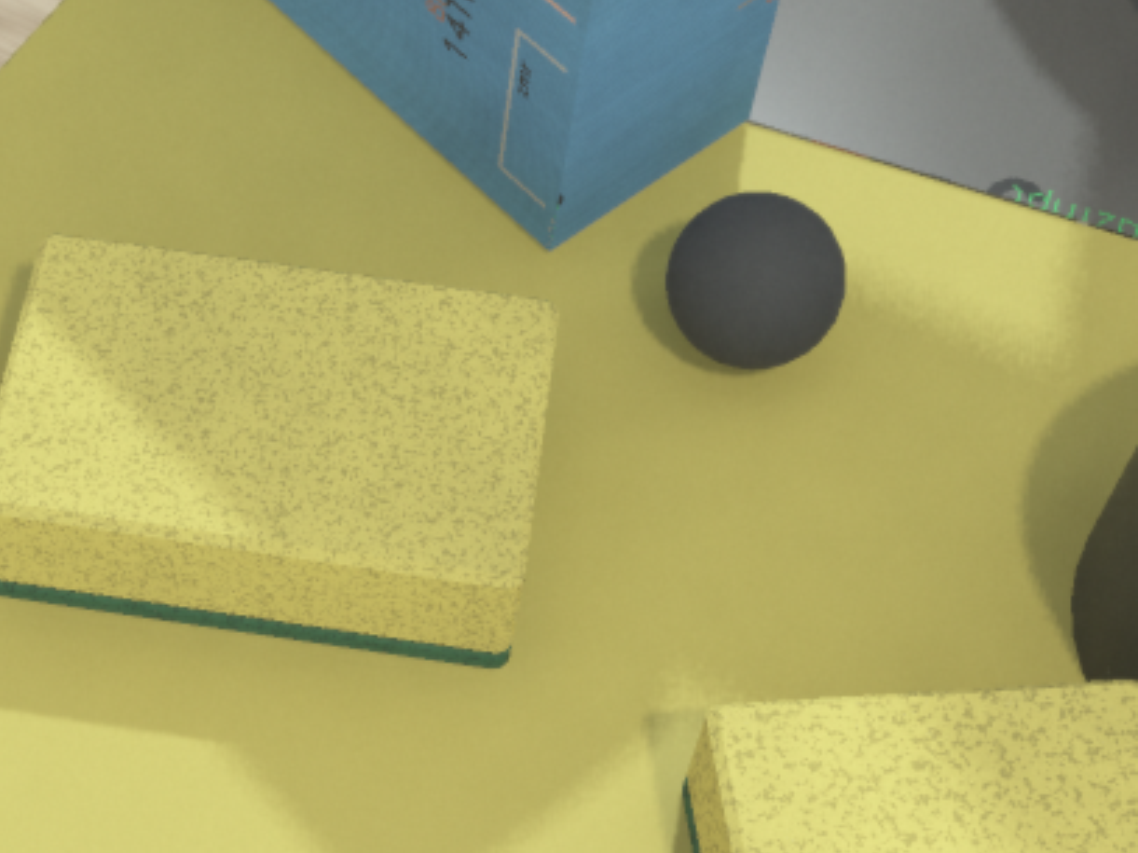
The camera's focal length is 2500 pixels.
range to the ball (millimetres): 541
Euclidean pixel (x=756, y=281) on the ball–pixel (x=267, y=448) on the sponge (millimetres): 115
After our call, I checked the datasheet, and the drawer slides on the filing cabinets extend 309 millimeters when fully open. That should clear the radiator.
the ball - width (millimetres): 39
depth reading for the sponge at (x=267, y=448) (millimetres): 517
